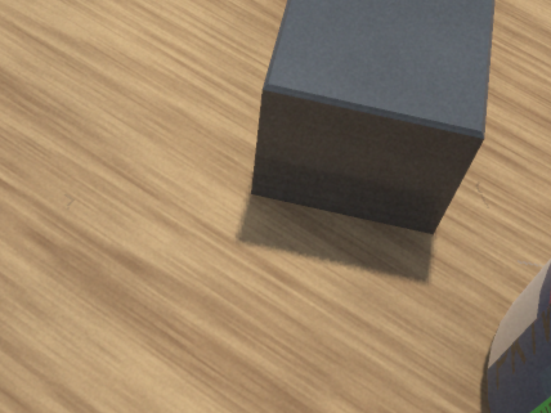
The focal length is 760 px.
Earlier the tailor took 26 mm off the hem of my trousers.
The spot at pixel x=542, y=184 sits 202 mm from the camera.
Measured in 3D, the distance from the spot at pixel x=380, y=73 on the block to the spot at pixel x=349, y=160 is 21 mm.
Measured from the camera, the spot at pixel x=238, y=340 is 171 mm away.
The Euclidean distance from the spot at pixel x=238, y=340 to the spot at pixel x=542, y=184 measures 94 mm.
